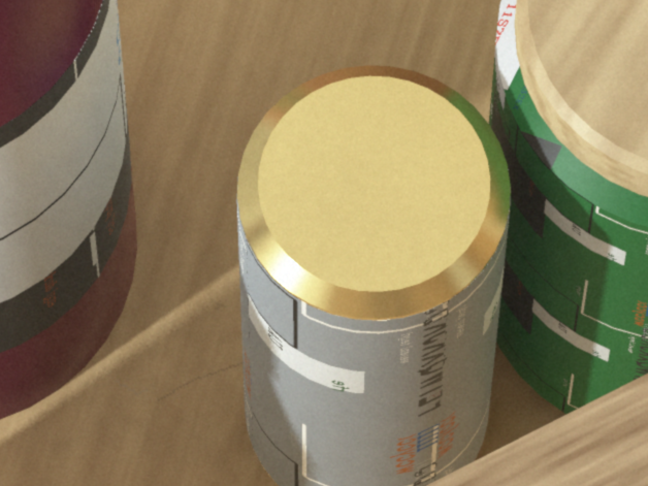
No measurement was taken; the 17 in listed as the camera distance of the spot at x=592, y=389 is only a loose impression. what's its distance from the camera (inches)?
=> 41 in from the camera.
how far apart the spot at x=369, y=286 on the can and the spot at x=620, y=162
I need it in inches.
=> Around 2 in, point to point.
